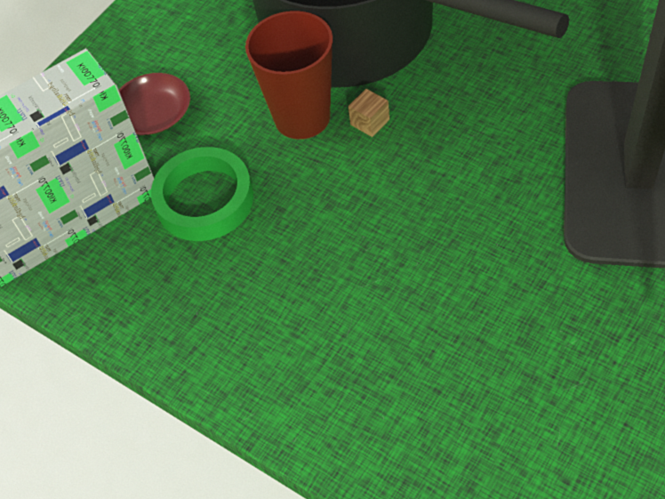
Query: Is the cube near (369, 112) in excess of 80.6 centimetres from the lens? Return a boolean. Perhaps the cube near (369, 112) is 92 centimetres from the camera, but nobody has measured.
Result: true
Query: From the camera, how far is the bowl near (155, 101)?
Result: 105.6 centimetres
